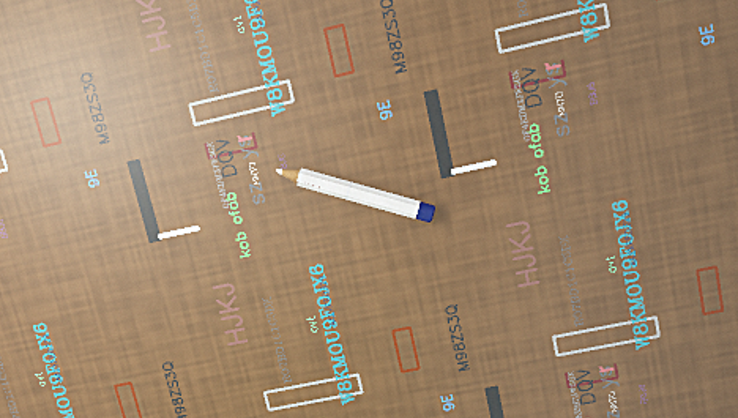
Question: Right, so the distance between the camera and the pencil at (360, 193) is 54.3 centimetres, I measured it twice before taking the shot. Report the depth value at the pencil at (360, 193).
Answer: It's 54.3 centimetres away.

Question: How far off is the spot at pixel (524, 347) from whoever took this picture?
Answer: That's 56.1 centimetres.

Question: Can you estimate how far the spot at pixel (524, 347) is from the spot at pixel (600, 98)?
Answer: Straight line: 19.8 centimetres.

